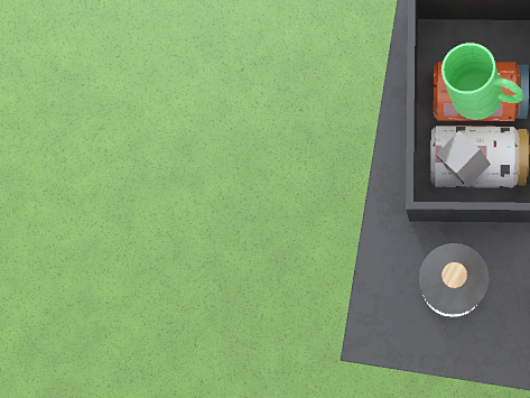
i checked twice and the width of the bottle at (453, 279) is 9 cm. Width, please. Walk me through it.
Real span = 9.0 cm (from the question)
There's nothing to calculate: the width is 9.0 cm.
